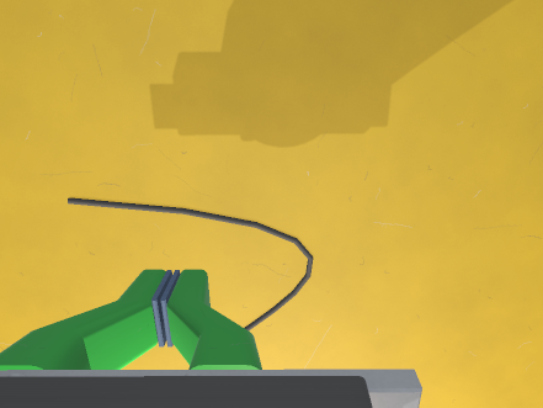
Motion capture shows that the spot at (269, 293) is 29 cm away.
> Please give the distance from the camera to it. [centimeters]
29 cm.
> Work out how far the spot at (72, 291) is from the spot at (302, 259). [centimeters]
Around 17.4 cm.
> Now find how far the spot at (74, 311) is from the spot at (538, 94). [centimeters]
Around 35.6 cm.
